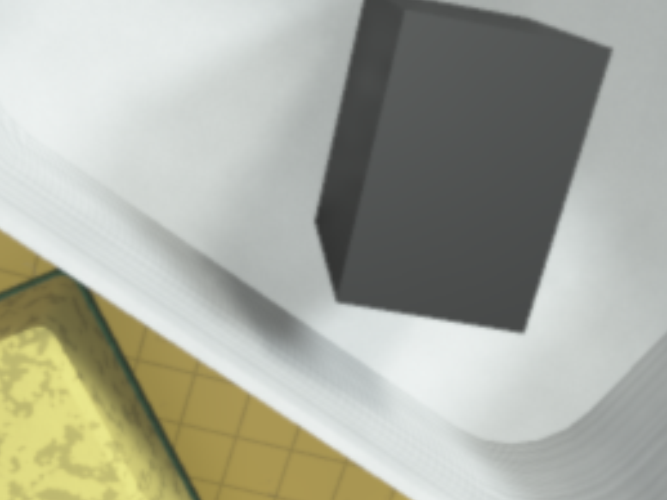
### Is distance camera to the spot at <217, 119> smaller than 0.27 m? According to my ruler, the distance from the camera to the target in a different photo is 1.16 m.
yes

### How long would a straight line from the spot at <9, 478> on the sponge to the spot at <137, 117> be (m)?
approximately 0.08 m

